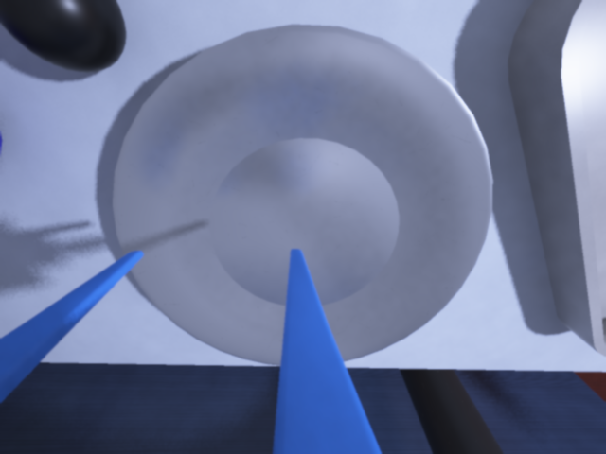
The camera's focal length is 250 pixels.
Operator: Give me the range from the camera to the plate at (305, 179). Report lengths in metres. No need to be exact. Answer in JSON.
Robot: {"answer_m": 0.16}
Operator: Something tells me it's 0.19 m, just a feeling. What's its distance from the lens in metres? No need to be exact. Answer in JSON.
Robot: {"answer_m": 0.16}
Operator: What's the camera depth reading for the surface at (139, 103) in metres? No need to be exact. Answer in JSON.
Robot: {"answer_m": 0.14}
